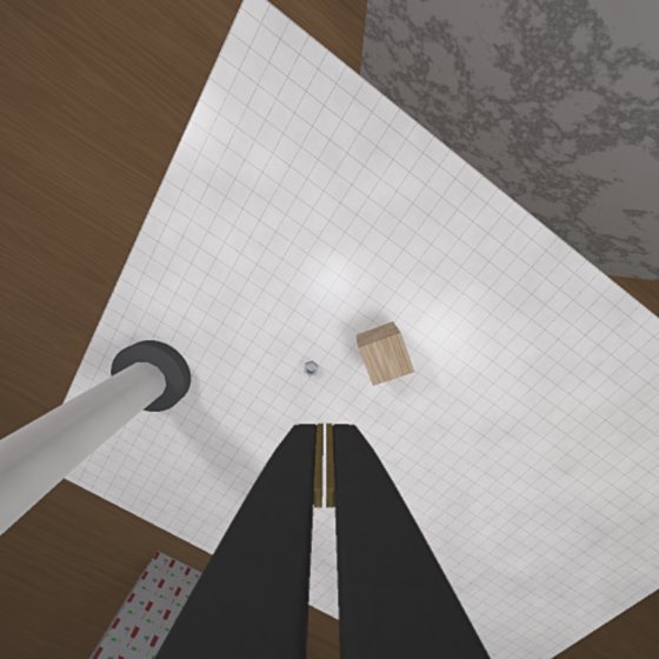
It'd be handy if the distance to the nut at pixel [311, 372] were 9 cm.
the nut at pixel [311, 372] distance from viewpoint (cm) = 34
